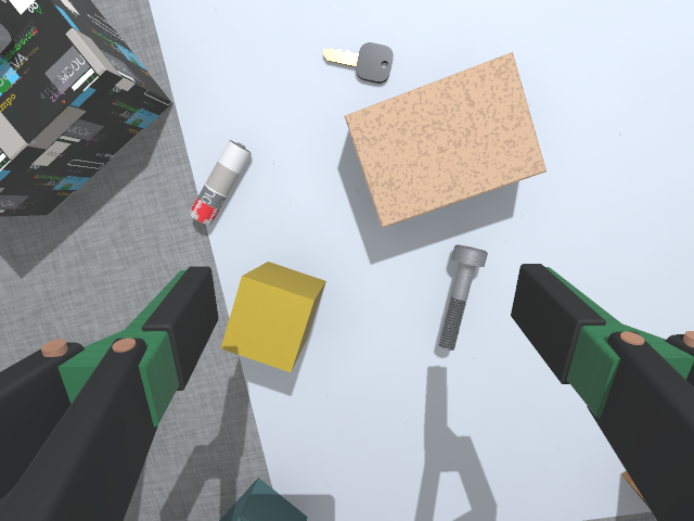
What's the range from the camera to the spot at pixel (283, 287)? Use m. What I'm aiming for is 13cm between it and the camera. Approximately 0.206 meters.
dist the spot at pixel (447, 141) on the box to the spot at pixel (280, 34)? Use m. Approximately 0.118 meters.
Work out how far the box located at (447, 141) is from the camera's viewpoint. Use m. Approximately 0.198 meters.
